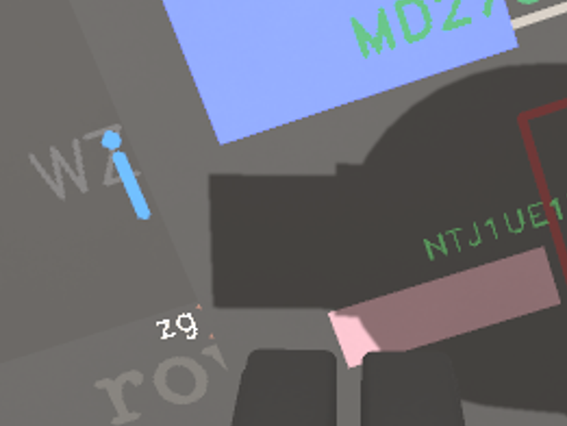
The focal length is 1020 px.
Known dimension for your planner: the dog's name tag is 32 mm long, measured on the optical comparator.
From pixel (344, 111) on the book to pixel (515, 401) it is 59 mm.
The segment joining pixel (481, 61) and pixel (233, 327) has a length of 60 mm.
